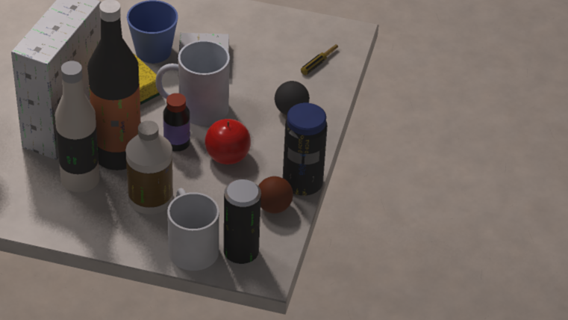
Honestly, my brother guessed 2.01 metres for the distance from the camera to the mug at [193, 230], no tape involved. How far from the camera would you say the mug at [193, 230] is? The camera is separated from the mug at [193, 230] by 2.34 metres.
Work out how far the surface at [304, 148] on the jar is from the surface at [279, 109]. The Euclidean distance from the surface at [304, 148] on the jar to the surface at [279, 109] measures 0.2 metres.
